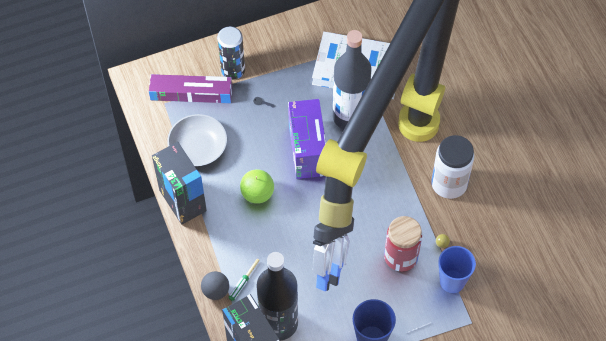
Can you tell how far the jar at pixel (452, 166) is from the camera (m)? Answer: 2.57 m
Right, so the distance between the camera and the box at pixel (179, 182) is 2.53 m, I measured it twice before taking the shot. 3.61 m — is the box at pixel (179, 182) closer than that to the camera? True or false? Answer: true
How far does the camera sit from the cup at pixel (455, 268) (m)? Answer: 2.6 m
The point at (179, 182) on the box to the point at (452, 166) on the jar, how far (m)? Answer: 0.54 m
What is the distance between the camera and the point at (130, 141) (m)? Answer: 3.21 m
